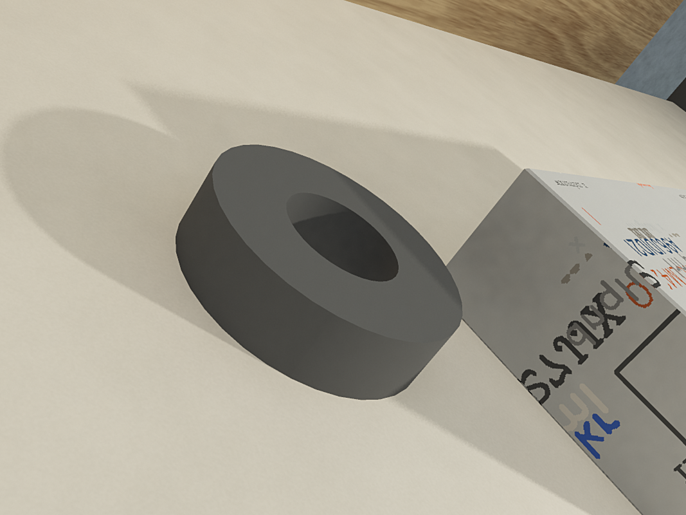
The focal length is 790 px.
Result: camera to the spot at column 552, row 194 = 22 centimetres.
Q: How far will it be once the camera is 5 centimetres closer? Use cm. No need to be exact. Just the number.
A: 17
